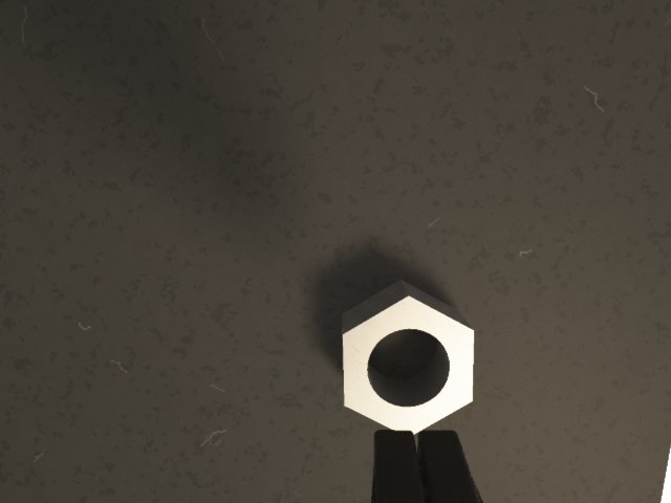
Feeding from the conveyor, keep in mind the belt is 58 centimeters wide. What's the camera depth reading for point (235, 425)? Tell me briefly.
18 centimeters.
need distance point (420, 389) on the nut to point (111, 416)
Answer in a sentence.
It comes to 10 centimeters.
